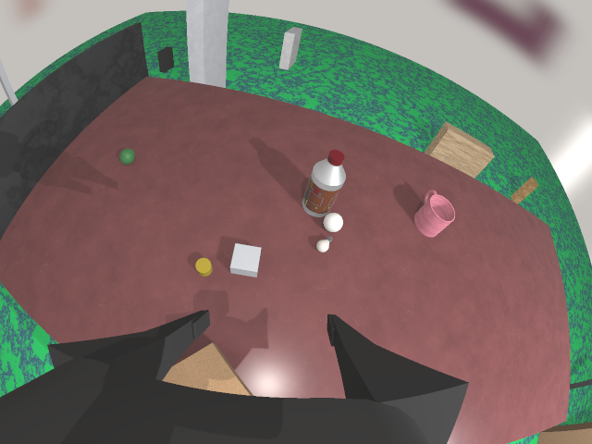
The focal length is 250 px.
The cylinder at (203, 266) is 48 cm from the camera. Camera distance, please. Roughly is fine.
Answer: 48 cm
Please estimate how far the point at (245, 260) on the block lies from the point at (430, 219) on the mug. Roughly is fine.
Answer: around 48 cm
